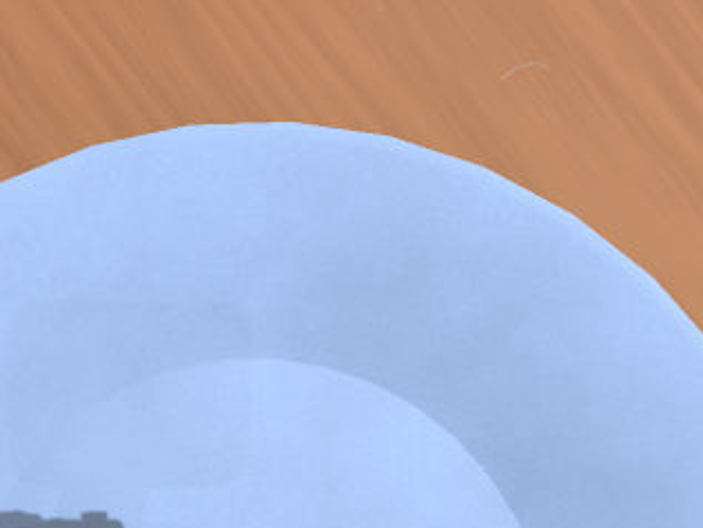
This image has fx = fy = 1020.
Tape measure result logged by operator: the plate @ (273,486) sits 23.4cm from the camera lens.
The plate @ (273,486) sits 23.4cm from the camera.
